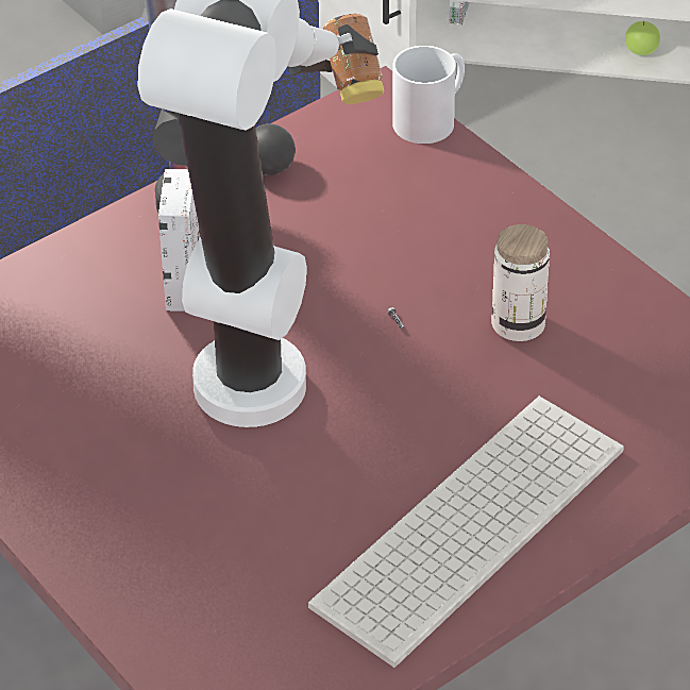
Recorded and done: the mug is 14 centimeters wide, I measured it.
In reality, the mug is 14 centimeters wide.
